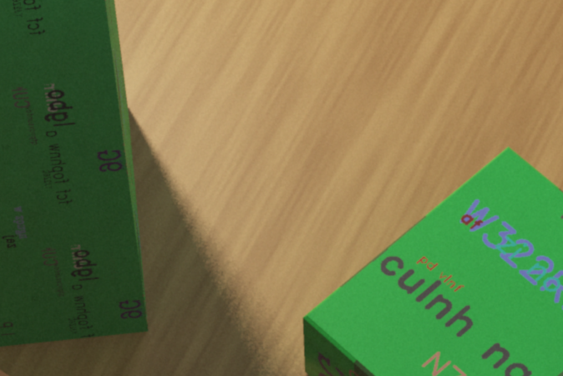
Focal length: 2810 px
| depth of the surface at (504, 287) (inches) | 26.3 |
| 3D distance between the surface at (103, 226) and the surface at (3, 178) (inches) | 1.2 |
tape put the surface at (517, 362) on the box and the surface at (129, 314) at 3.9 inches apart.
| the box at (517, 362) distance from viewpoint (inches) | 26.1 |
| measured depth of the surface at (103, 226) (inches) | 26 |
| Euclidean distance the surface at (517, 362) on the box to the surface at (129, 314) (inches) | 3.9 |
